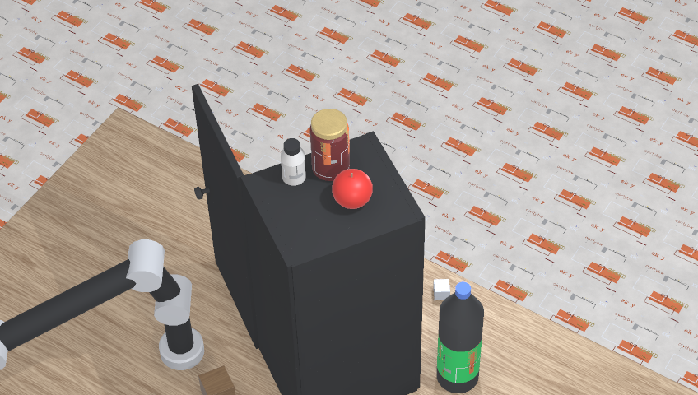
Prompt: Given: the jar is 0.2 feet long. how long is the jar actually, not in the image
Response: 0.2 feet

